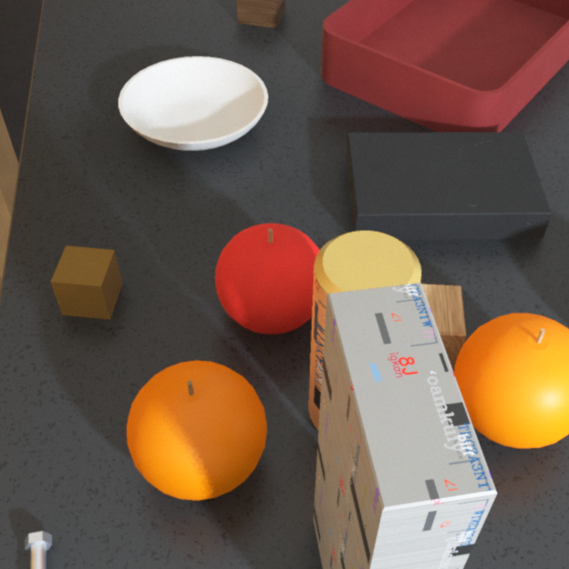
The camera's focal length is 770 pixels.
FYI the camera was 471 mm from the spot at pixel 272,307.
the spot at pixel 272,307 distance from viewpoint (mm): 471
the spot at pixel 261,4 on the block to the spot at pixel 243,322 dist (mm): 399
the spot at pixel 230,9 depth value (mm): 798
